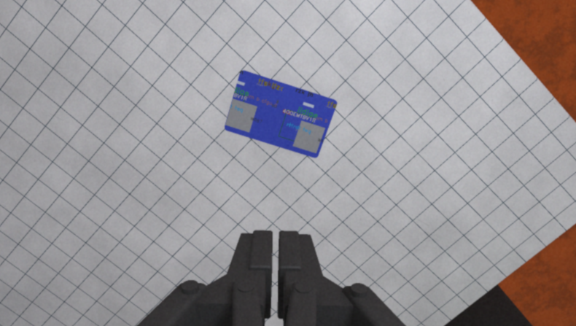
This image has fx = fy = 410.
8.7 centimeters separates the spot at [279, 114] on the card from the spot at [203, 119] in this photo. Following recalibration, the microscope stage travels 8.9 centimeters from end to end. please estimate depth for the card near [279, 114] around 46.8 centimeters
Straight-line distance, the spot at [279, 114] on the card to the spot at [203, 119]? 8.7 centimeters
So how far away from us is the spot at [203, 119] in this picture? around 47 centimeters
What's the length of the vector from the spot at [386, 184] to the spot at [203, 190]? around 21.9 centimeters
